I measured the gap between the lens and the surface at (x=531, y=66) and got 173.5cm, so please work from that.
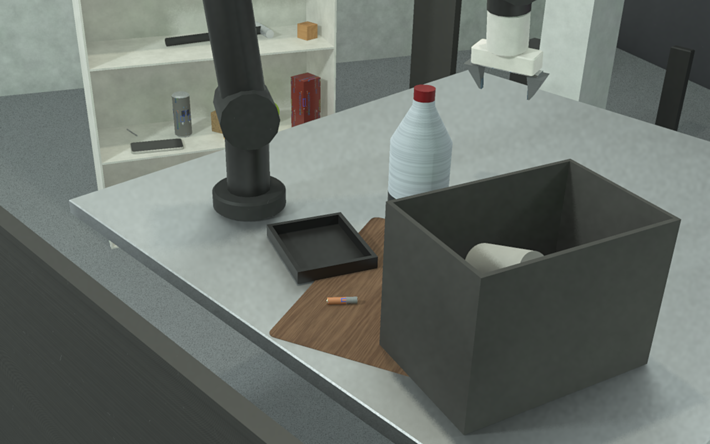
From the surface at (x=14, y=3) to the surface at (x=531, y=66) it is 336.1cm.
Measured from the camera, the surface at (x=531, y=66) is 173.5cm away.
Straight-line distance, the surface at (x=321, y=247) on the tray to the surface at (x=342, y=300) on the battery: 19.8cm.
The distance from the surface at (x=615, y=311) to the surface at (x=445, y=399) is 28.6cm.
